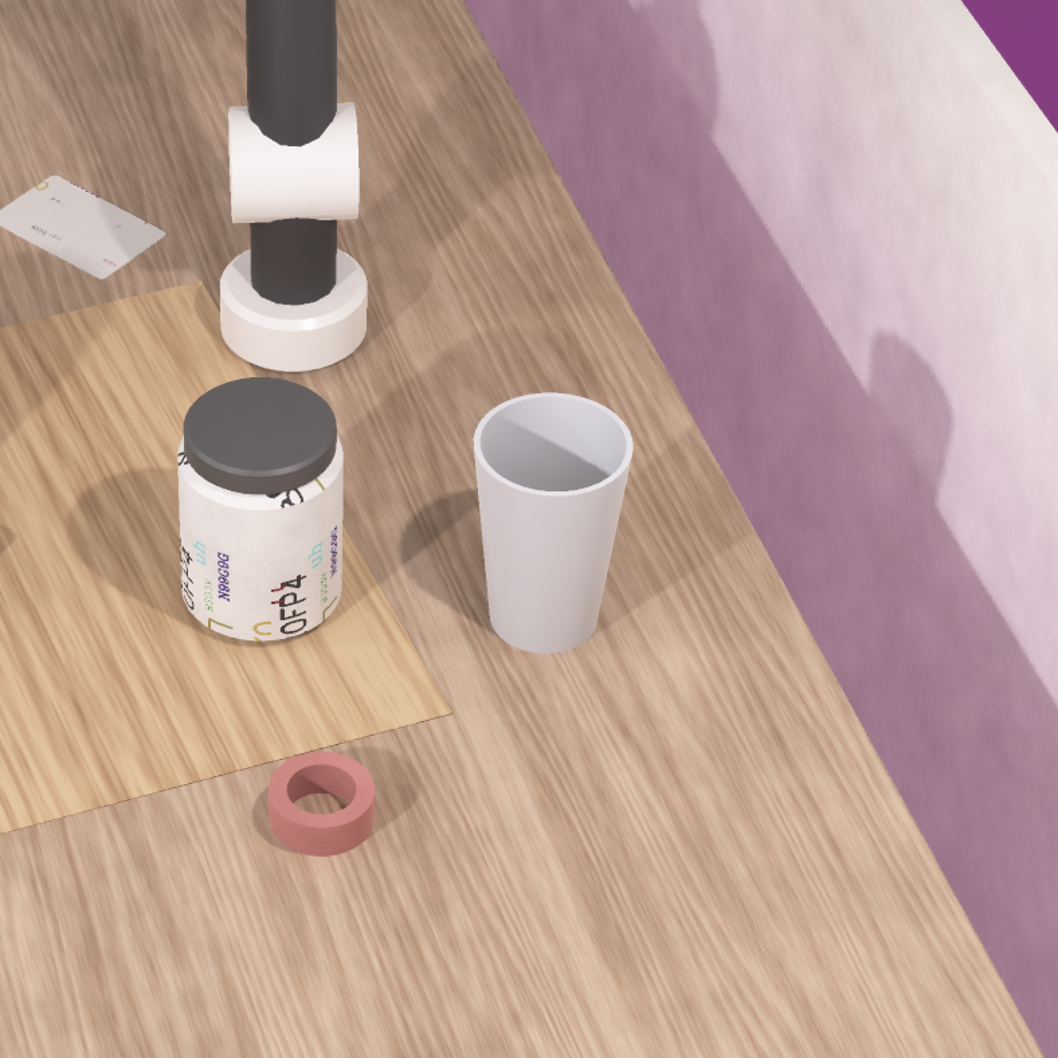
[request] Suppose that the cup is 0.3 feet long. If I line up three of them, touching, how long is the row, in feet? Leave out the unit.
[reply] 0.9
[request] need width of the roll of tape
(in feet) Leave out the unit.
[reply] 0.1
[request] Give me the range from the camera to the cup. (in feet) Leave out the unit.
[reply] 4.2
